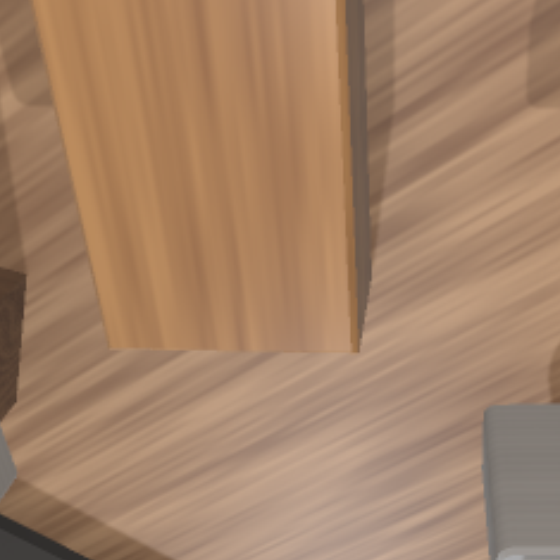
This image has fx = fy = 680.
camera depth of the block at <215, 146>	82 mm
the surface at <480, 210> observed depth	102 mm
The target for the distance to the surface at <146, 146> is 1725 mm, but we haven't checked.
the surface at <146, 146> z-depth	84 mm
